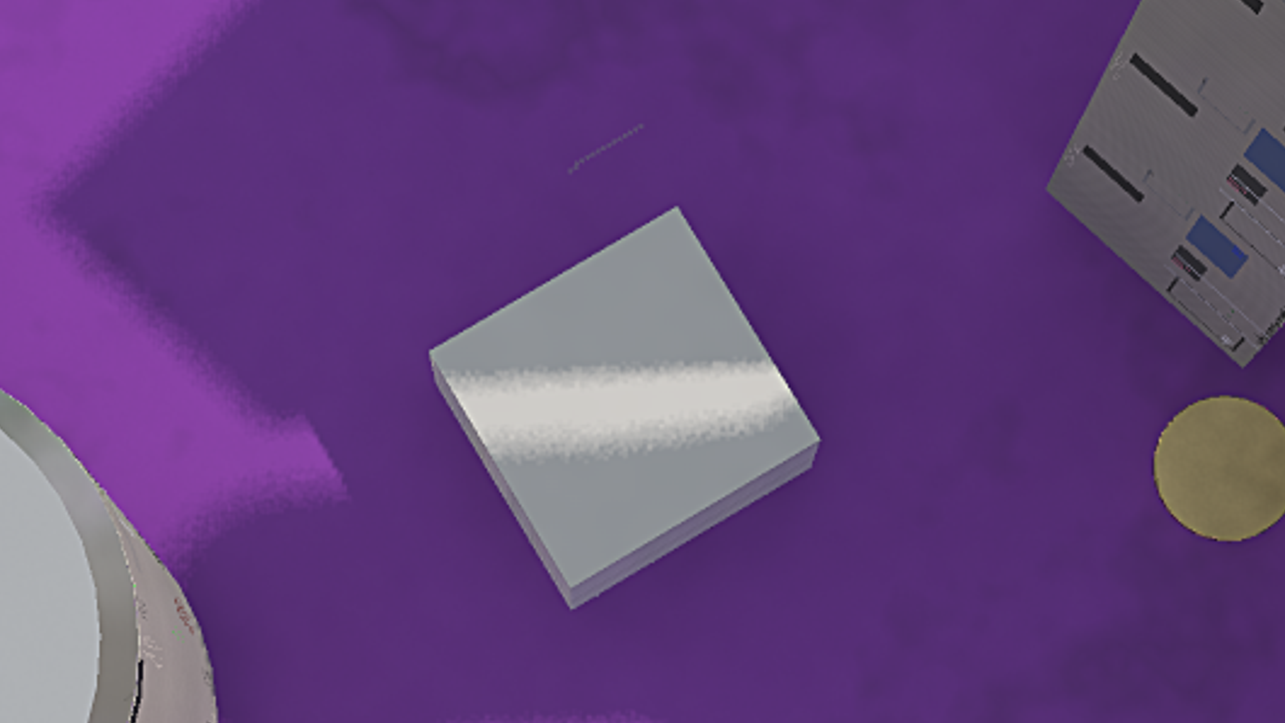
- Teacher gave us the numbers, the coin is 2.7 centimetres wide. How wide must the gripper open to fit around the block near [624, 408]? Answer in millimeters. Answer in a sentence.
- Measured across, the block near [624, 408] comes to 53 millimetres.
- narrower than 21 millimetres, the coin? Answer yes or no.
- no
